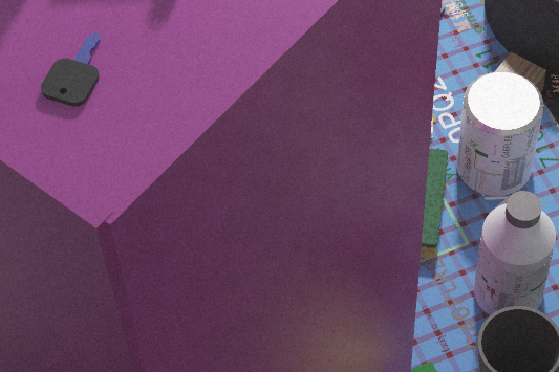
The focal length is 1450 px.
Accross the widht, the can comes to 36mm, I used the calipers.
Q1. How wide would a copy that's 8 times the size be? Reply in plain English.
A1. Going by the figure you gave, it's 288mm.

